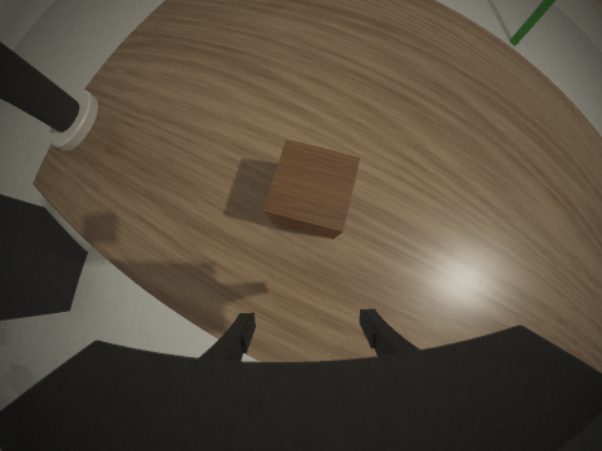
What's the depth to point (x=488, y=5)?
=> approx. 123.6 cm
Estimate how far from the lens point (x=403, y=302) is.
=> approx. 22.7 cm
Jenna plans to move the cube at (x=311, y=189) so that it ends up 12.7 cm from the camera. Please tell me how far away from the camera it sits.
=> approx. 18.3 cm
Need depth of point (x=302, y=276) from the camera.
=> approx. 23.1 cm
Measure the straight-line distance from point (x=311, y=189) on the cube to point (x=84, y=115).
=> approx. 31.8 cm
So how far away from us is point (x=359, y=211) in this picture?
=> approx. 23.9 cm
